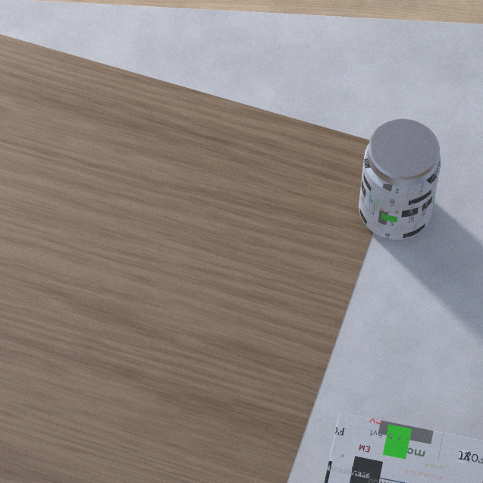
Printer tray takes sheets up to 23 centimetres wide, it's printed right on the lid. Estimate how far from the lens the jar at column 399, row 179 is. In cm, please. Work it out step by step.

True span ≈ 6.4 cm
Opposite edges: (362, 172), (436, 186)
Span in pixels = √((436 − 362)² + (186 − 172)²) = 75 px
Focal length ≈ 1770 px
Depth = focal length × true span ÷ span in pixels = 1770 × 6.4 ÷ 75 = 151.0 cm
